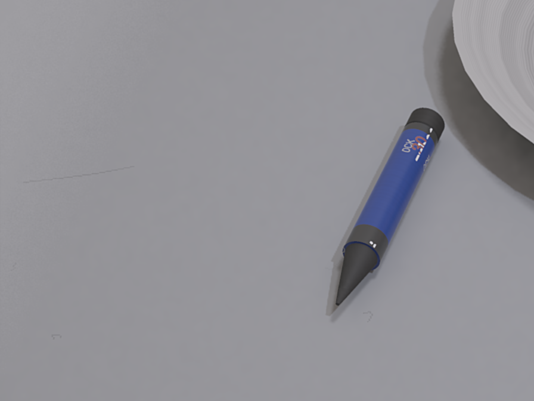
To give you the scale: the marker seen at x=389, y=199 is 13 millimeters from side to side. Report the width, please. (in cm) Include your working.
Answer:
Physical span = 1.3 cm (as stated)
No estimate is needed, so the answer is 1.3 cm.
